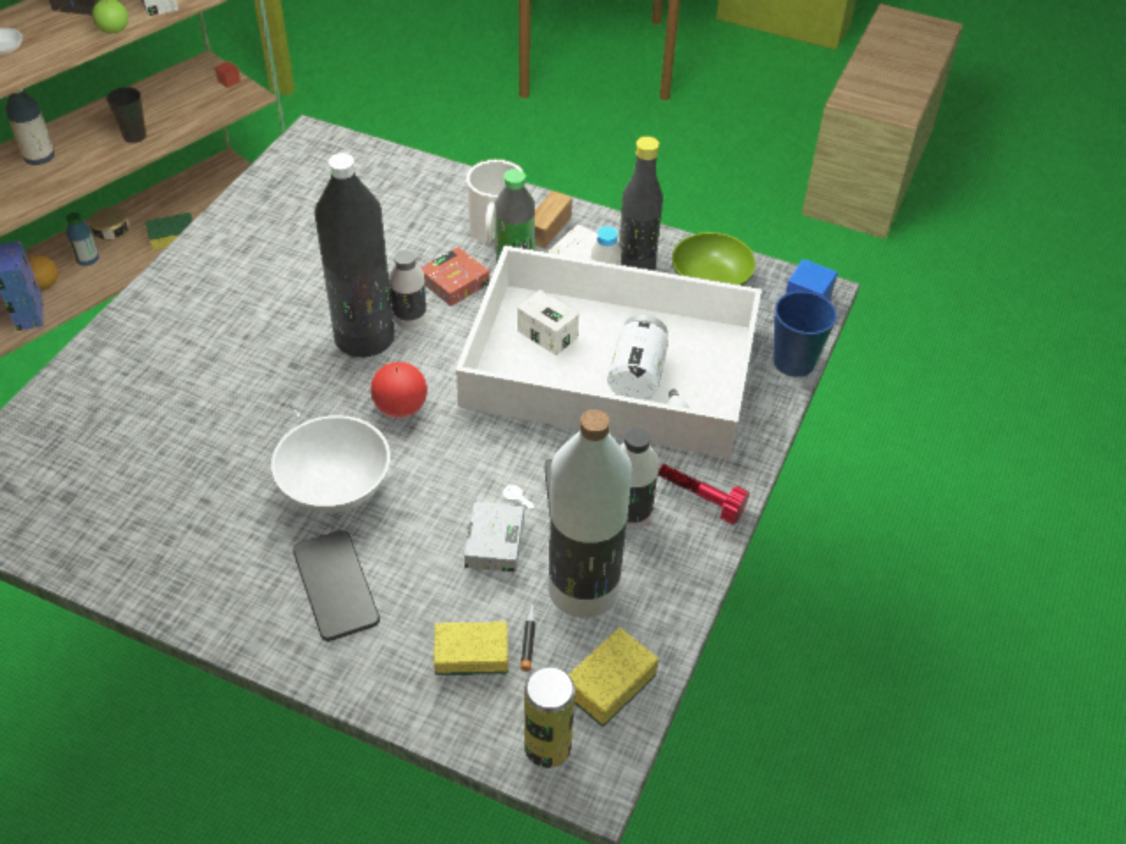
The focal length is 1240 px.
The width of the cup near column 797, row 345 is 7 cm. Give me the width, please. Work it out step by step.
Actual size: about 7.0 cm, as given
There's nothing to calculate: the width is 7.0 cm.
